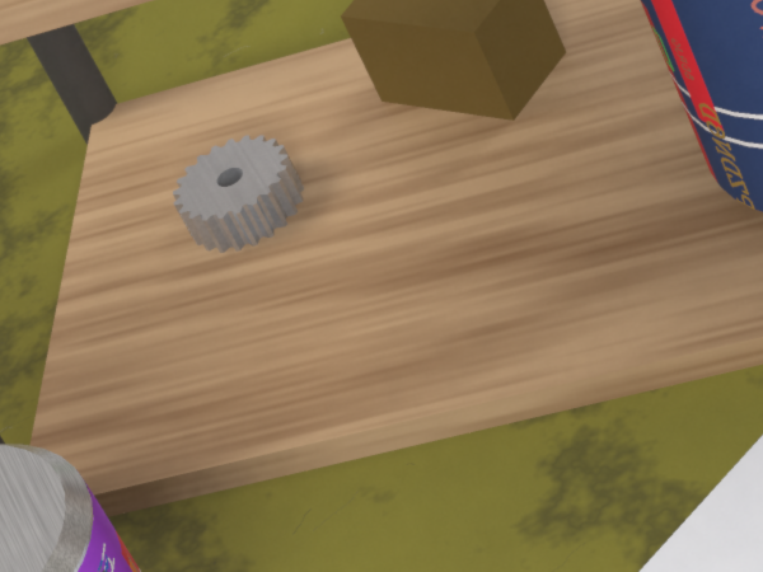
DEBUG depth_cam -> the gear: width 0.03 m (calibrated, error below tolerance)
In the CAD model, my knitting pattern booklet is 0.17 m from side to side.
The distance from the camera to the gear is 0.72 m.
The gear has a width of 0.03 m.
